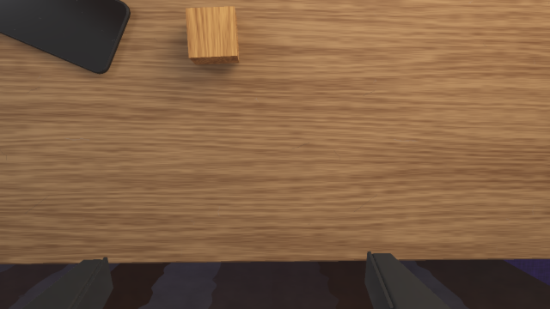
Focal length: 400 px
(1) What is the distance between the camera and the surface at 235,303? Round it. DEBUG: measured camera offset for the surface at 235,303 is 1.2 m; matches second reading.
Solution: 1.2 m
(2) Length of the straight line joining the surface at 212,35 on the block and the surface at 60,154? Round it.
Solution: 0.28 m
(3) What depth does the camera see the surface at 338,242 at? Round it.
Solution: 0.6 m
